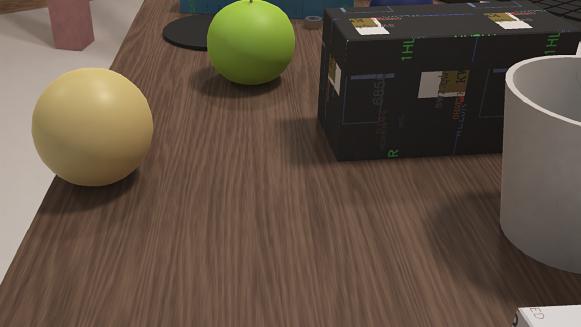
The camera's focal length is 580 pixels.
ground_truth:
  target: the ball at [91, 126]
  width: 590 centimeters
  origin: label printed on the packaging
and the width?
I think there's been a mix-up: it looks like 6.4 centimeters, not 590 centimeters.
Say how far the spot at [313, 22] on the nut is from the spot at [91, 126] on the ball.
roughly 32.6 centimeters
